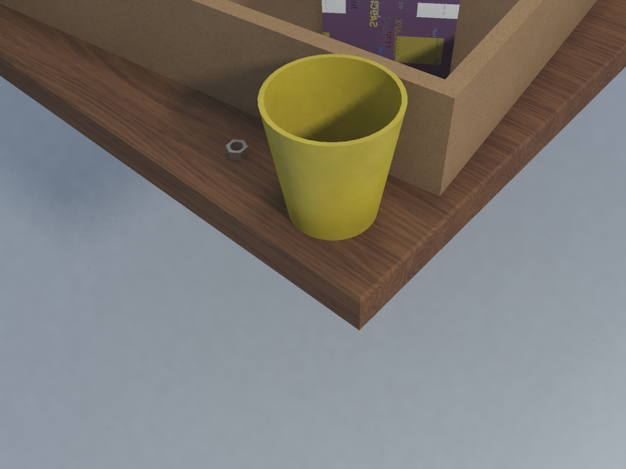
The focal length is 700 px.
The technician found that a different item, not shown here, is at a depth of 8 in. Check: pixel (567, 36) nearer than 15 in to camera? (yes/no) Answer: No.
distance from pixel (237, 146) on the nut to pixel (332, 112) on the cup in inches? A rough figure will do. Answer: 3 in.
